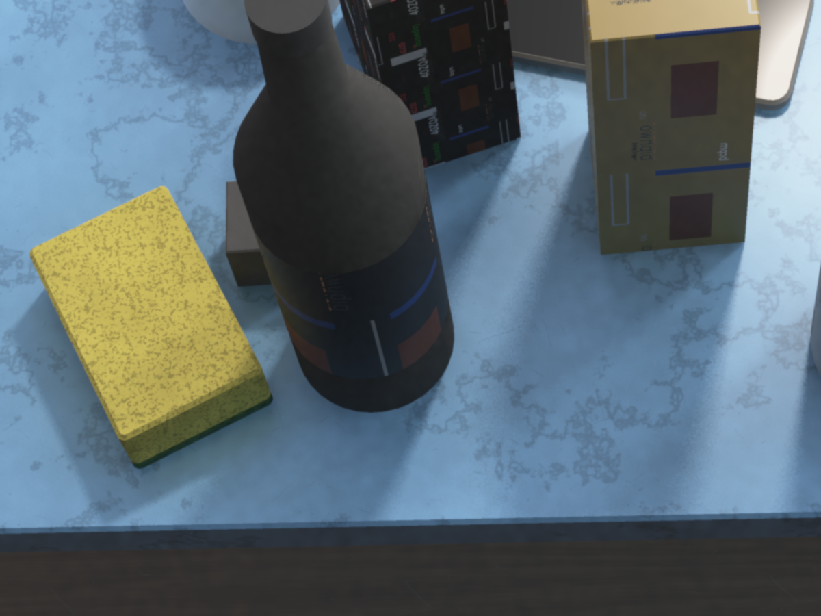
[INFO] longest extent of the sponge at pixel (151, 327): 12 cm
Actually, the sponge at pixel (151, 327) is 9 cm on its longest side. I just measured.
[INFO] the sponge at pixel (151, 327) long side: 9 cm
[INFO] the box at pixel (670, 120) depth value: 78 cm
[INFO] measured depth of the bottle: 72 cm
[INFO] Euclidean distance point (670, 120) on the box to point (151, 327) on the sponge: 20 cm
